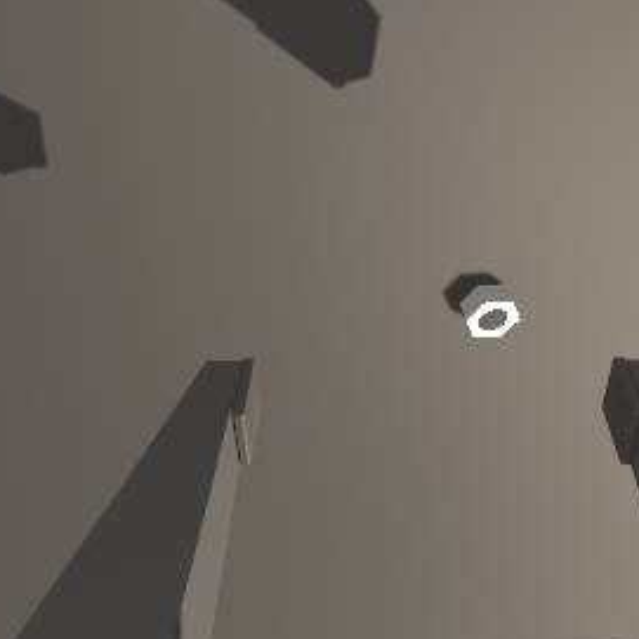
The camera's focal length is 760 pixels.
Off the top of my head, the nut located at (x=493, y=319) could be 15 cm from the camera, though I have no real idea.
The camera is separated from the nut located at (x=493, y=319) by 20 cm.
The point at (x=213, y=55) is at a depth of 14 cm.
